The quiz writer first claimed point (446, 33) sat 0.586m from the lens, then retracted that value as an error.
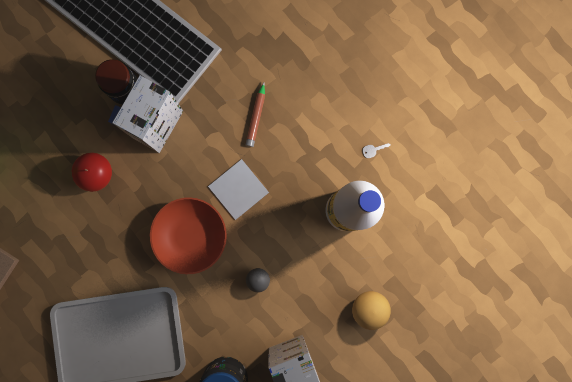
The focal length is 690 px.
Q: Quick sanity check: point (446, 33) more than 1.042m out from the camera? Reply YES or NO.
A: YES
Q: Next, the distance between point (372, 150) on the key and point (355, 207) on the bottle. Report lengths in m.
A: 0.277m
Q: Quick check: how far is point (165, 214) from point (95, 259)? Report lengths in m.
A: 0.153m
